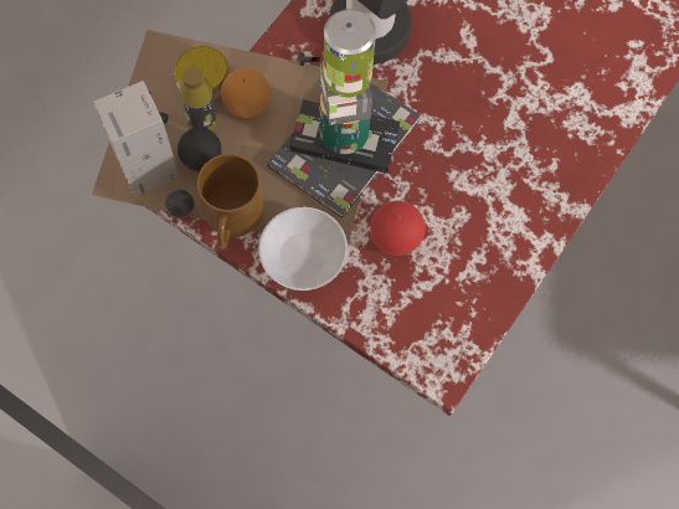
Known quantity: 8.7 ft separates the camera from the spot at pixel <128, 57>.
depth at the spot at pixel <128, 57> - 8.7 ft
